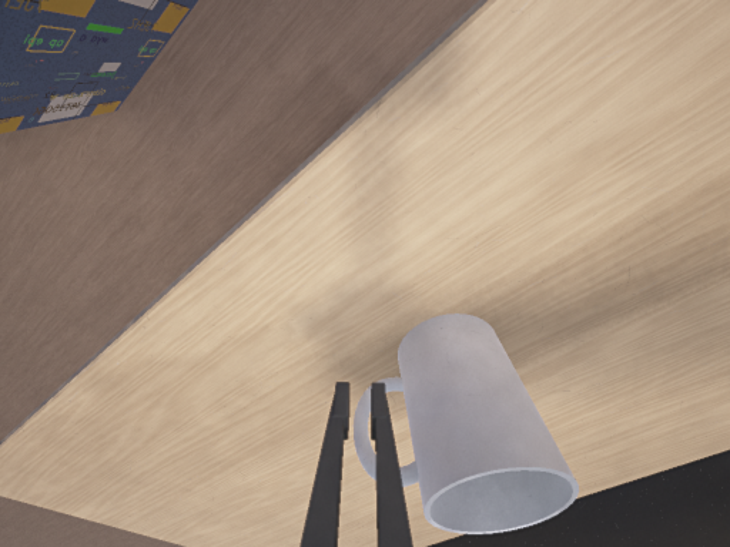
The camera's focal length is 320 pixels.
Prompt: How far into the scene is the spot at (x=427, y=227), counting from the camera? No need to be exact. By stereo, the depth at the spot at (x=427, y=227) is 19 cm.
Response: 19 cm

